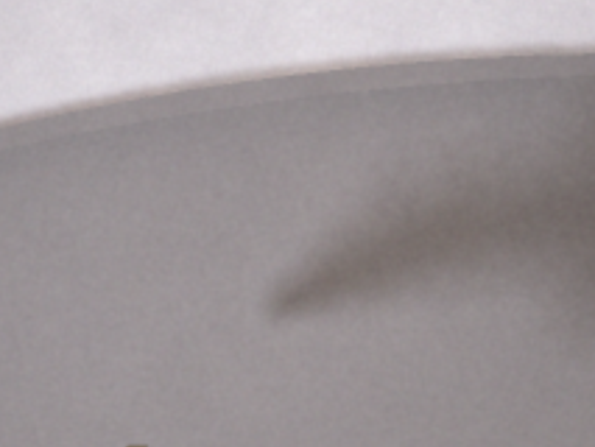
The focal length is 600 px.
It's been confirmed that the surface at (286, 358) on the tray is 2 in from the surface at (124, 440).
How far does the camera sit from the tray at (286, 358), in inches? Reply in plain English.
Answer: The depth at the tray at (286, 358) is 6 in.
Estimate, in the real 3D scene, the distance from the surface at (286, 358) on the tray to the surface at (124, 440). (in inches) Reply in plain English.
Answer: The 3D distance between the surface at (286, 358) on the tray and the surface at (124, 440) comes to 2 in.
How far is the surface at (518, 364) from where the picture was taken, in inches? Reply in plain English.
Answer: Seen from the camera, the surface at (518, 364) lies at a depth of 6 in.
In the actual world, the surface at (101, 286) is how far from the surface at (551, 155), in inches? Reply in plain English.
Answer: Measured in 3D, the distance from the surface at (101, 286) to the surface at (551, 155) is 4 in.
